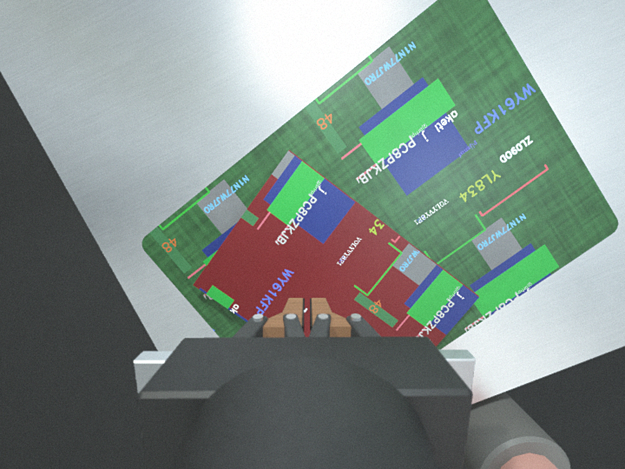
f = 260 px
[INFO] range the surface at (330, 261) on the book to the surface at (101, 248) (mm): 210
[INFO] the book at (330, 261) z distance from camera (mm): 222
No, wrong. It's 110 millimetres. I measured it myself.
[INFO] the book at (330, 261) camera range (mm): 110
